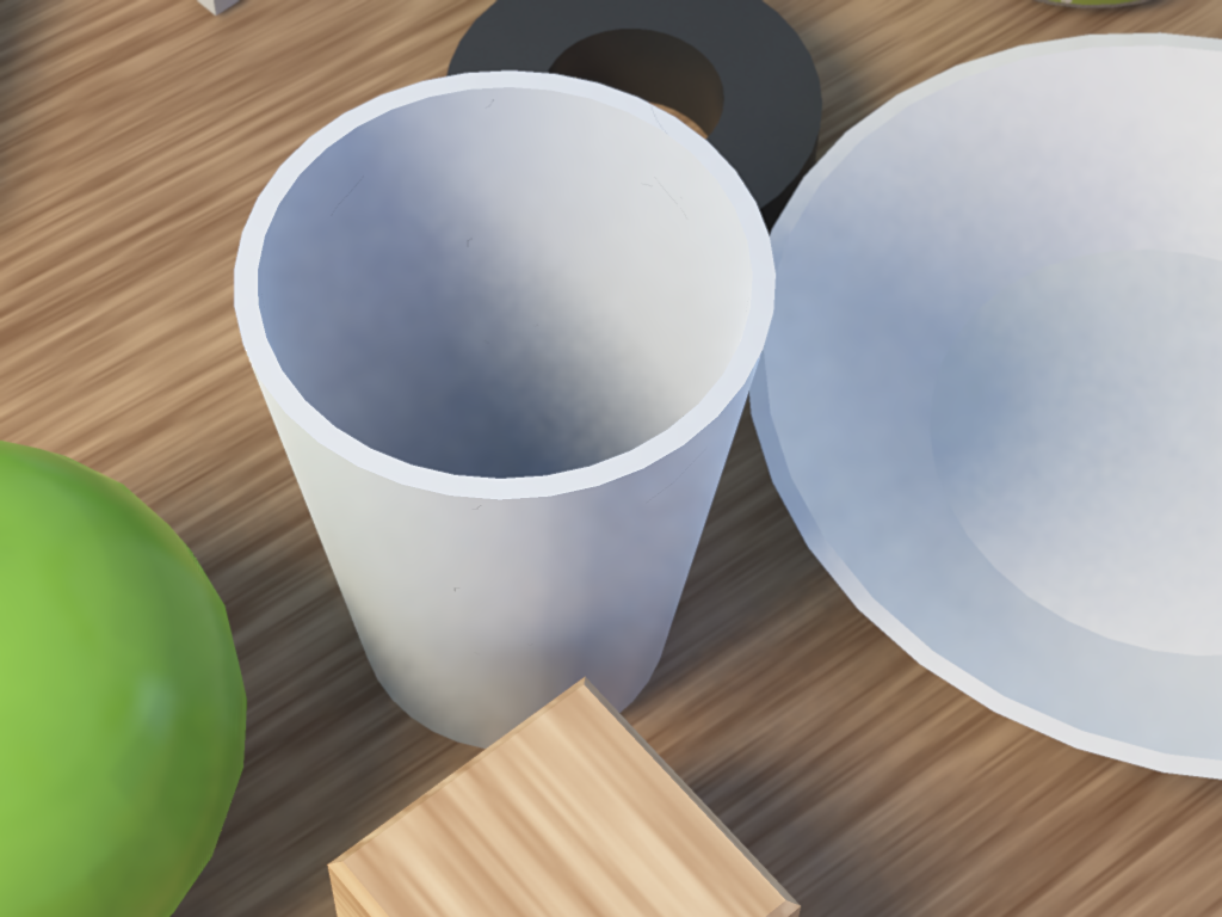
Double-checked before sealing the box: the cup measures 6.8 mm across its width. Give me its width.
It looks closer to 6.8 cm, so I'd double-check that 6.8 mm.

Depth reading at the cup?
37 cm

